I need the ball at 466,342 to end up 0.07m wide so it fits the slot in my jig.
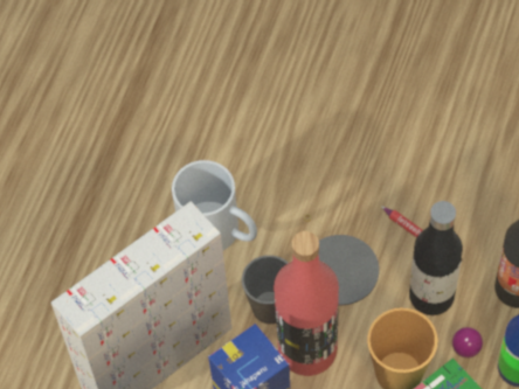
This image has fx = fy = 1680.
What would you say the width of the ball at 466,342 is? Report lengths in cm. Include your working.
Depth ~ 211.4 cm
Edges: (451, 342), (482, 342)
Size in pixels = 482 - 451 = 31 px
Actual size = depth * size in pixels / focal length = 211.4 * 31 / 1680 = 3.9 cm
